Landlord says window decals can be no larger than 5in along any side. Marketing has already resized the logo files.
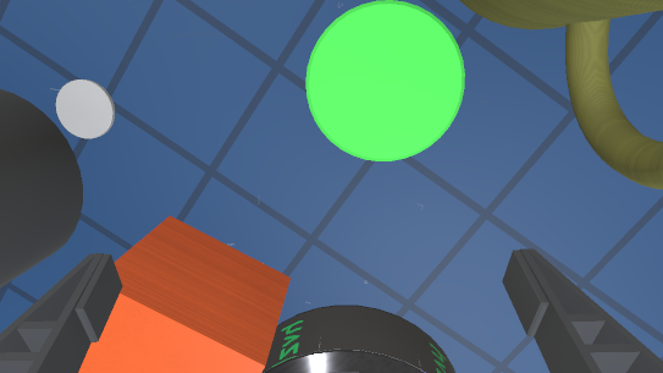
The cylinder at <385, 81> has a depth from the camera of 4.4in.
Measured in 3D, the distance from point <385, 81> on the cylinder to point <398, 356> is 3.3in.
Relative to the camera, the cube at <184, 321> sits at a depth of 4.6in.
